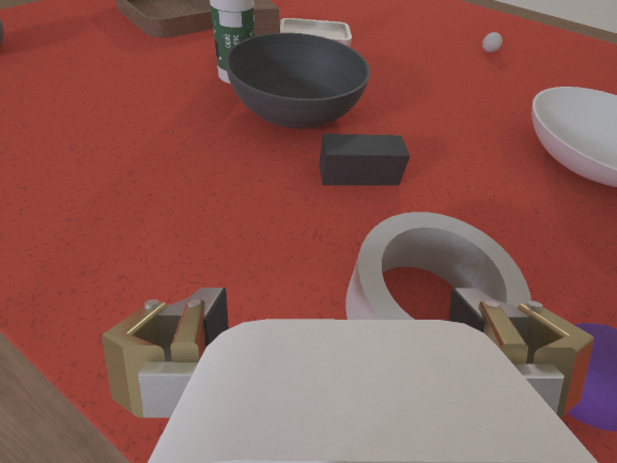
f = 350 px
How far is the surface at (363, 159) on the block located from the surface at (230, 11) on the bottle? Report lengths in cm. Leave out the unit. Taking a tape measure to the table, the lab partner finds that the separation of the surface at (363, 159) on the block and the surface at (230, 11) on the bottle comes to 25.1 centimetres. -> 25.1
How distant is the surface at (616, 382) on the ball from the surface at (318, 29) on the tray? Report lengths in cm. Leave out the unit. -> 63.4
